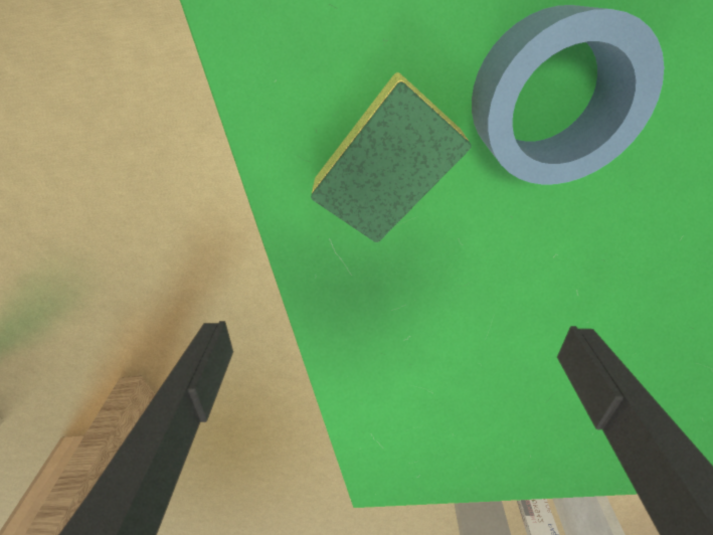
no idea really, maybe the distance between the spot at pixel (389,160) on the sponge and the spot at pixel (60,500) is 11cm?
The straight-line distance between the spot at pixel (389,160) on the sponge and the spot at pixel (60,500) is 172.8cm.
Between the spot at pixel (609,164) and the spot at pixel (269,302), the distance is 127.6cm.
